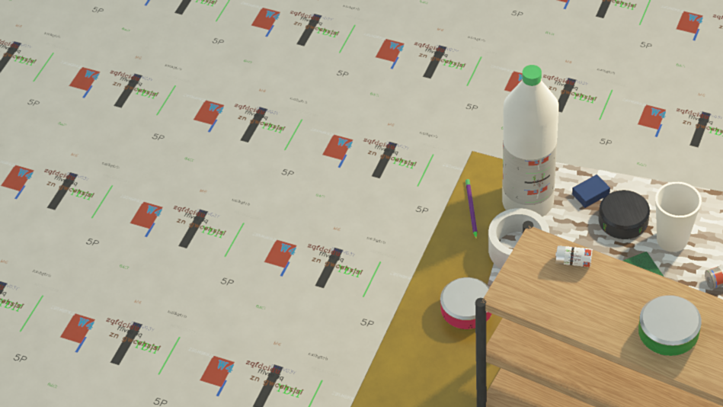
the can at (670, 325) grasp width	0.08 m
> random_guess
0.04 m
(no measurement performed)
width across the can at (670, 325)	0.08 m
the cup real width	0.07 m
